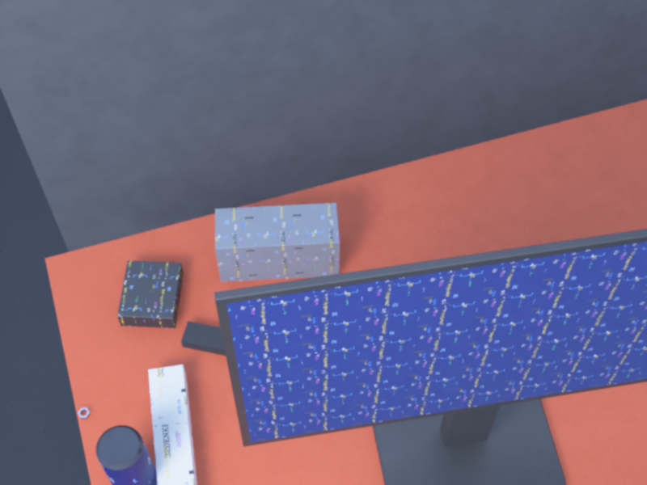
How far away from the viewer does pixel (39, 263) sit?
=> 231.4 cm
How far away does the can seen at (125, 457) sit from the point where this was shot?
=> 109.8 cm
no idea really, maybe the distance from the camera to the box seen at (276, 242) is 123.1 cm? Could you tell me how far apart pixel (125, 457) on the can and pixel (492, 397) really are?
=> 41.2 cm
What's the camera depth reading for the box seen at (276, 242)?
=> 130.3 cm
